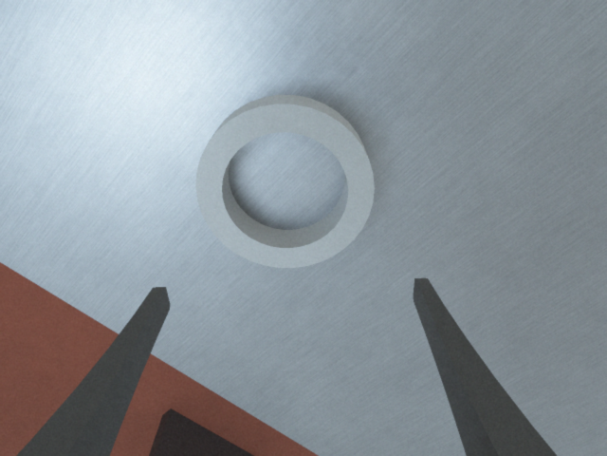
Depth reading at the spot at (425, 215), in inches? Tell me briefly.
Close to 11.3 inches.
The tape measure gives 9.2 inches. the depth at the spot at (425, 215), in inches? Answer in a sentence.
The answer is 9.2 inches.
